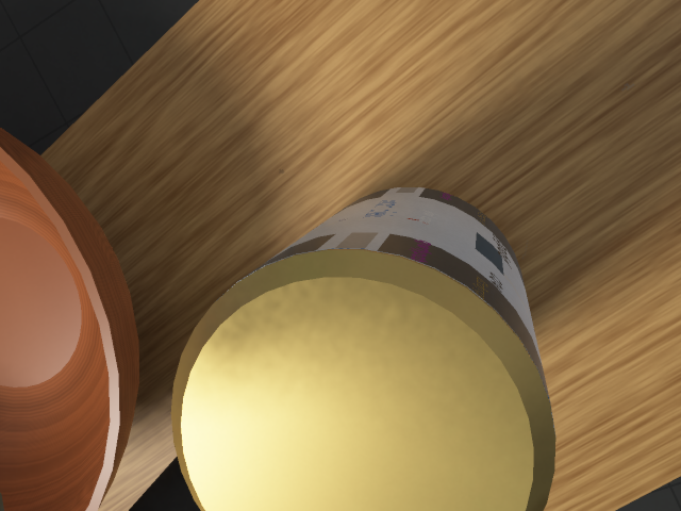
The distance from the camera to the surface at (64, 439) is 25 cm.
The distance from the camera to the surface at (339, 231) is 14 cm.
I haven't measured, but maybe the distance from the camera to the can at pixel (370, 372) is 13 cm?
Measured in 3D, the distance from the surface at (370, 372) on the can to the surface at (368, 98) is 12 cm.
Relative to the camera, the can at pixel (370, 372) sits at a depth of 12 cm.
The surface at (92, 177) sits 24 cm from the camera.
